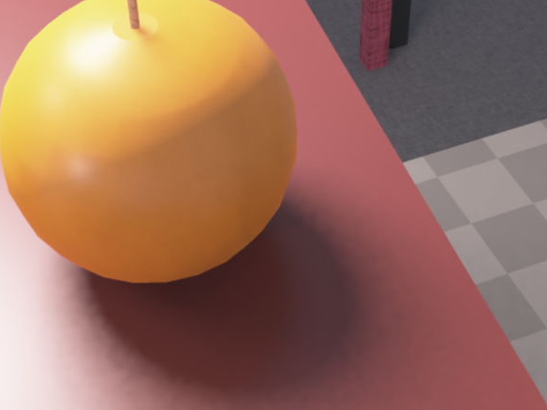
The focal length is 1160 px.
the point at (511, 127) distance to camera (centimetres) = 177.7
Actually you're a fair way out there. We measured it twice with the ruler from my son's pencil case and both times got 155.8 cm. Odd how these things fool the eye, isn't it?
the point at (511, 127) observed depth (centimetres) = 155.8
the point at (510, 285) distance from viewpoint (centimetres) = 64
